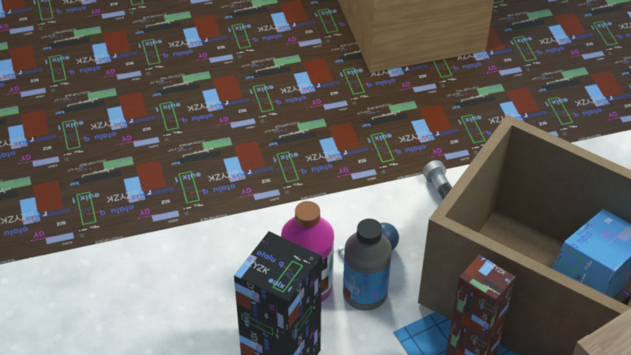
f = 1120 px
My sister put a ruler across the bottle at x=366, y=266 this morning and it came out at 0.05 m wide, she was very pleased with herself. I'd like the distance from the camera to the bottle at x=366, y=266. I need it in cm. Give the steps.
Physical size = 5.0 cm (as stated)
Endpoints: (344, 262), (389, 266)
Size in pixels = sqrt((389 - 344)^2 + (266 - 262)^2) = 45 px
Depth = focal length * physical size / size in pixels = 1120 * 5.0 / 45 = 124.4 cm
